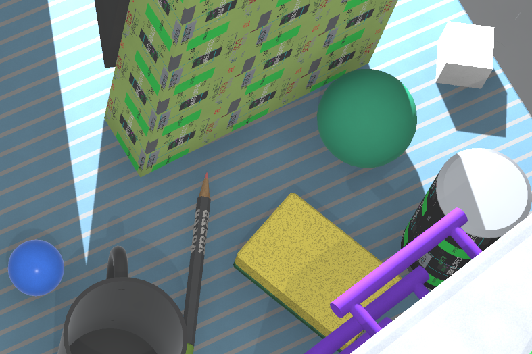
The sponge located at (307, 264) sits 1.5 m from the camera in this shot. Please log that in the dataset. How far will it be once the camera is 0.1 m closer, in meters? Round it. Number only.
1.4
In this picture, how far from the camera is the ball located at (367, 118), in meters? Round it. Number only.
1.5
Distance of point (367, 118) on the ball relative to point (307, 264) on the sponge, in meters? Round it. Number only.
0.1
